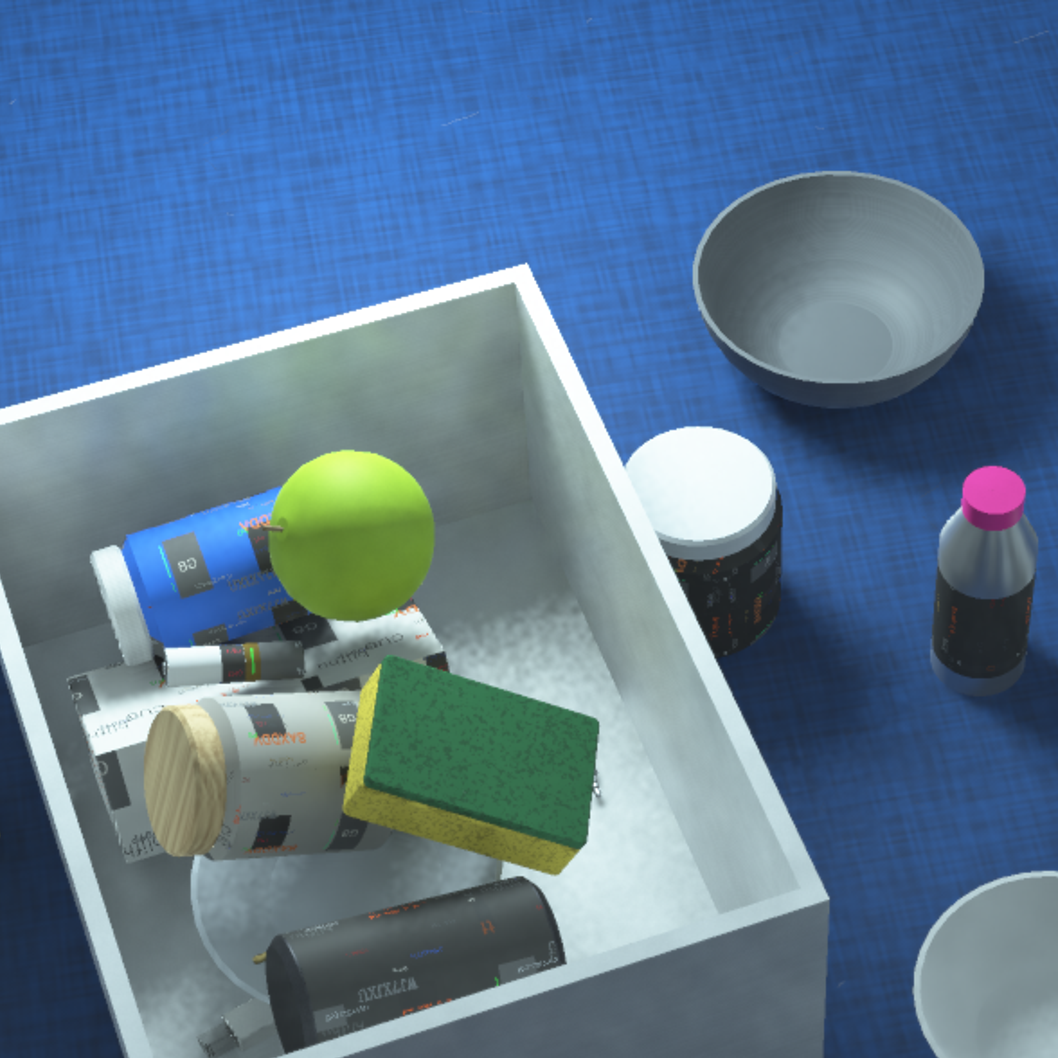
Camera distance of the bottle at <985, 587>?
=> 5.3 feet
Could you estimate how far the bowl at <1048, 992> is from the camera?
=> 5.2 feet
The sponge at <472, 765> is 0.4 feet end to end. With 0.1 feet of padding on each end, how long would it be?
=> 0.6 feet
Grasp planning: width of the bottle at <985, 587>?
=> 0.2 feet
